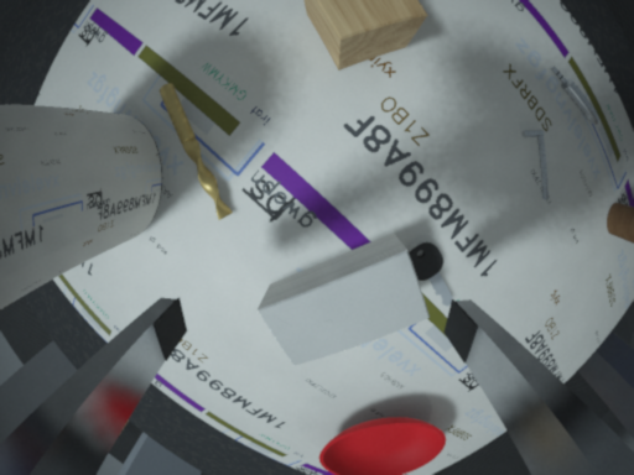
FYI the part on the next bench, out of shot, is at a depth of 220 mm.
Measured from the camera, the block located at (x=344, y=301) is 108 mm away.
